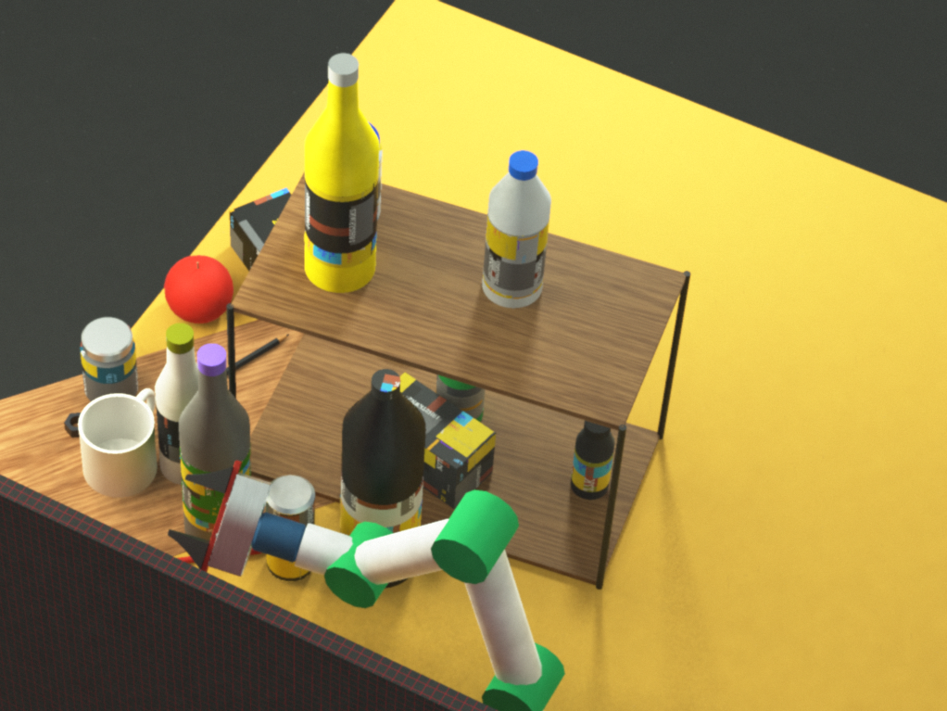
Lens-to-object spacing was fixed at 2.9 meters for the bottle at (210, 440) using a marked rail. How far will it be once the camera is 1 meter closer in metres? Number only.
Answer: 1.9
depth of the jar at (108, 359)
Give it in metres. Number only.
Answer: 3.1
